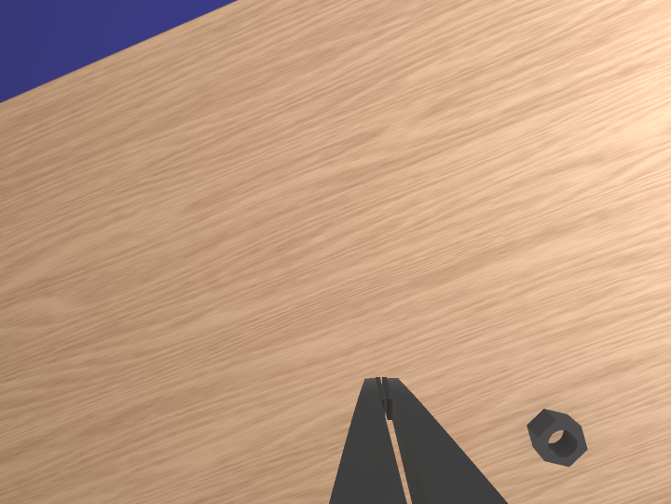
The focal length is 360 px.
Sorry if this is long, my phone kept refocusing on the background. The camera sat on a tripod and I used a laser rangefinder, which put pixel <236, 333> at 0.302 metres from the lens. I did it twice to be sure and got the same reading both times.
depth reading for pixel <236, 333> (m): 0.302
